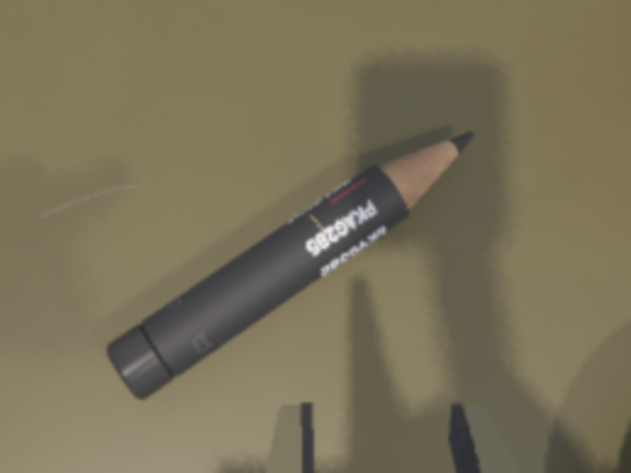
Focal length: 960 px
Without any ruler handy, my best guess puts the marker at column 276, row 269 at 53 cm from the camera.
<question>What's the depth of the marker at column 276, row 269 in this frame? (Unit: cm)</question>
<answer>That's 21.3 cm.</answer>
